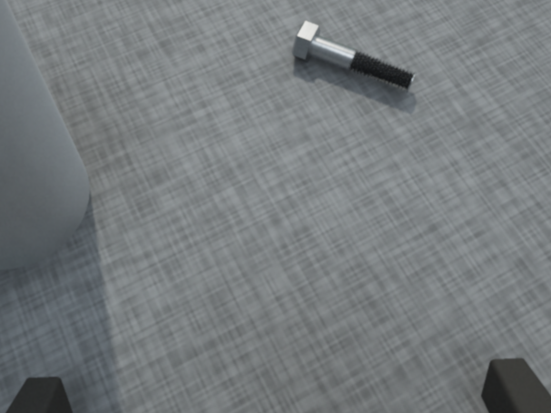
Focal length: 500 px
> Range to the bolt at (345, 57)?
179 mm
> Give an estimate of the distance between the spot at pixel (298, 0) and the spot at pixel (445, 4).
58 mm
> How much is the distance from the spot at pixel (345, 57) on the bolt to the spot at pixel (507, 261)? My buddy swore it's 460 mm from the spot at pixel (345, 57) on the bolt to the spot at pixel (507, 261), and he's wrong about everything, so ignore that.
88 mm
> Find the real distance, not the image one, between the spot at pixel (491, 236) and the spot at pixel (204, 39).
125 mm
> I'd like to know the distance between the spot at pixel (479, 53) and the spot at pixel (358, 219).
84 mm
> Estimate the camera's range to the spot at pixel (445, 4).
201 mm
